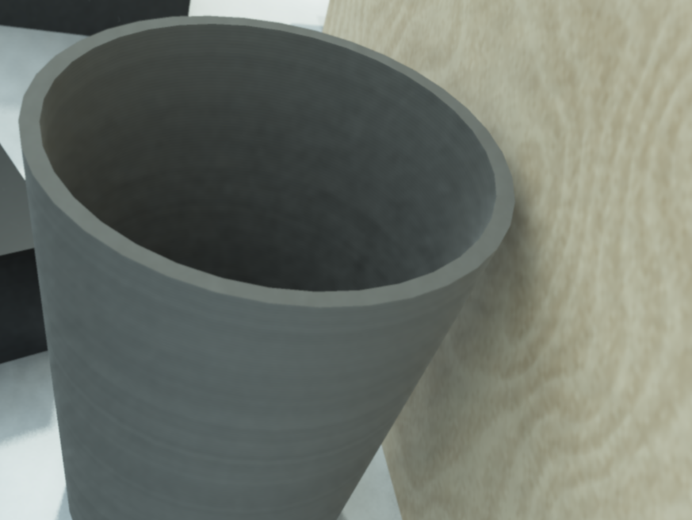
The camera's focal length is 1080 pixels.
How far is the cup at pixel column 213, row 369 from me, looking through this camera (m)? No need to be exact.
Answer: 0.15 m
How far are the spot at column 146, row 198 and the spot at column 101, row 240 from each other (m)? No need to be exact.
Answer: 0.06 m
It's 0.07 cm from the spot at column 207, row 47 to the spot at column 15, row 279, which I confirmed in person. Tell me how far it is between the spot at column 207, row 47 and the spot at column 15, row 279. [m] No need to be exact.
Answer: It looks closer to 0.07 m, so I'd double-check that 0.07 cm.
